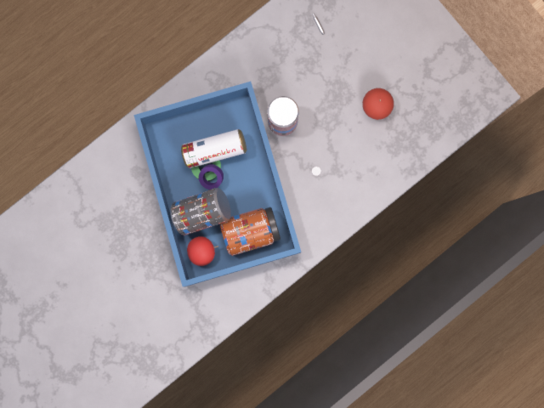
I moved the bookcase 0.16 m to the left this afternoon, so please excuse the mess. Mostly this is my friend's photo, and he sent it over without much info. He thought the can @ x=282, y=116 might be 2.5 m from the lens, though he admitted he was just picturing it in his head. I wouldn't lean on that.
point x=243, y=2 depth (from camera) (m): 2.86
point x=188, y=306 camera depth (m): 1.98
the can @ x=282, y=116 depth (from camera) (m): 1.89
